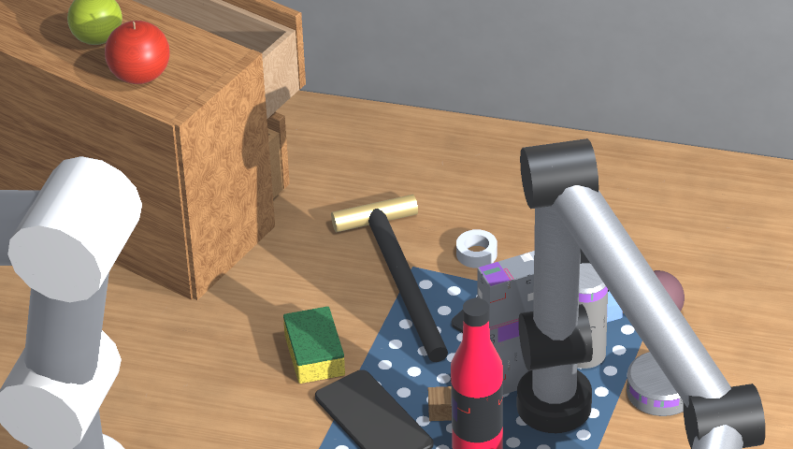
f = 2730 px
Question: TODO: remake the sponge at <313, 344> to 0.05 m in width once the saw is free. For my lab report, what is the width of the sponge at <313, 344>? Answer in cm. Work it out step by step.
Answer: Depth ≈ 334.2 cm
Edges: (290, 351), (338, 337)
Size in pixels = √((338 − 290)² + (351 − 337)²) = 50 px
Real size = depth × size in pixels / focal length = 334.2 × 50 / 2730 = 6.1 cm
